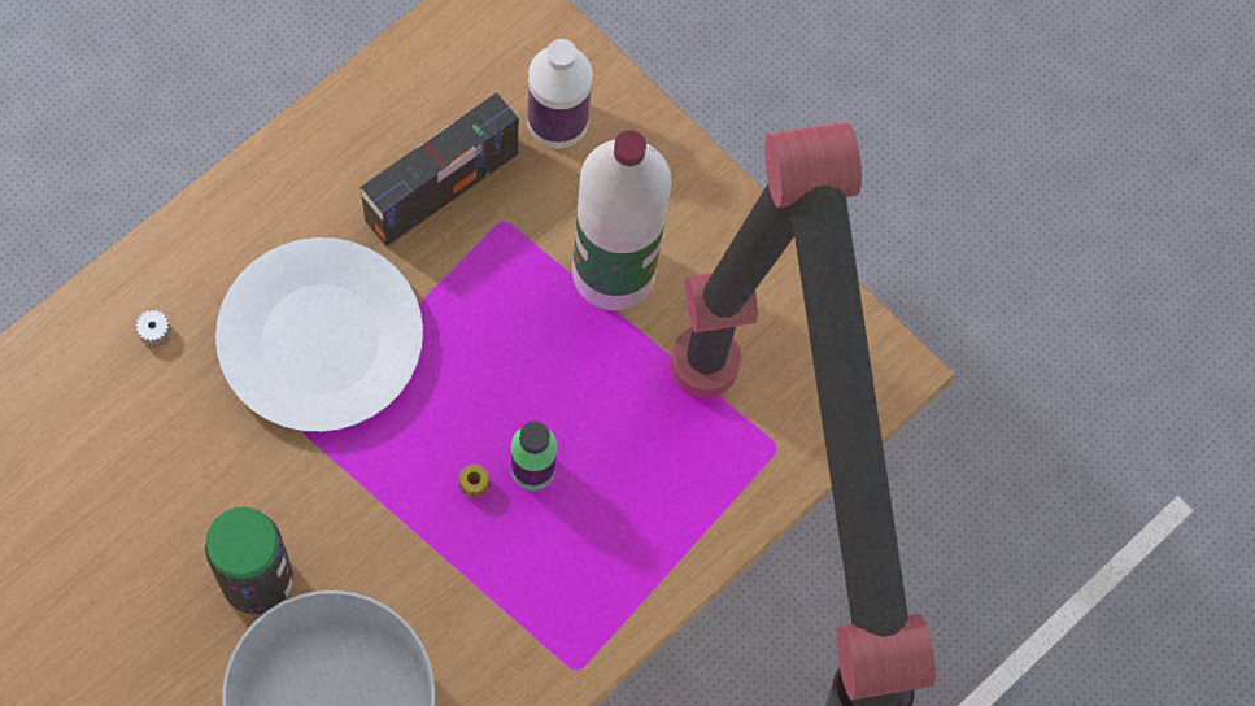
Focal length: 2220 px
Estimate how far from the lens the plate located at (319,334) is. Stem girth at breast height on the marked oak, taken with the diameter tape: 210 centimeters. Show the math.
Actual size ≈ 21.4 cm
Opposite edges: (227, 380), (410, 288)
Apparent size = √((410 - 227)² + (380 - 288)²) = 205 px
Depth = focal length · actual size / apparent size = 2220 · 21.4 / 205 = 231.7 cm
